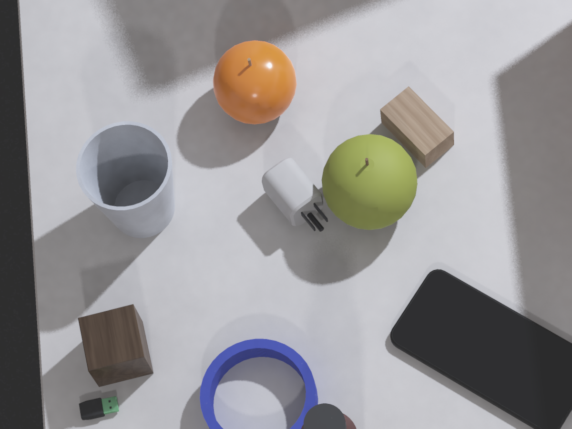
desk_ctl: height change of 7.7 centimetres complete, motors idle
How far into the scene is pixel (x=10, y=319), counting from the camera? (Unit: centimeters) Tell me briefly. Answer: Roughly 213 centimetres from the viewpoint.
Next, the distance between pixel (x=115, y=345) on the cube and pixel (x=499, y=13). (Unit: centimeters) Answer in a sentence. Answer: They're about 44 centimetres apart.
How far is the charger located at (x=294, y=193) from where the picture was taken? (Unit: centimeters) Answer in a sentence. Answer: It's 141 centimetres away.
